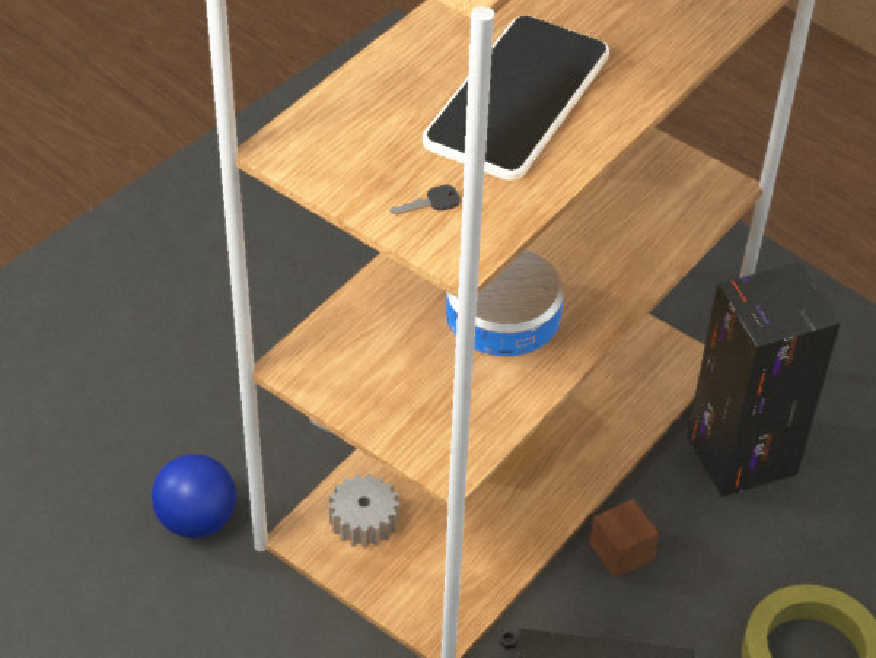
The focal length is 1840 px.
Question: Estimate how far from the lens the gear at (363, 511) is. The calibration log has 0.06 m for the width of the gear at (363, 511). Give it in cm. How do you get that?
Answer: Actual size = 6.0 cm, as given
Edge pixels: (330, 511), (398, 511)
Size in pixels = 398 − 330 = 68 px
Depth = focal length × actual size ÷ size in pixels = 1840 × 6.0 ÷ 68 = 162.4 cm
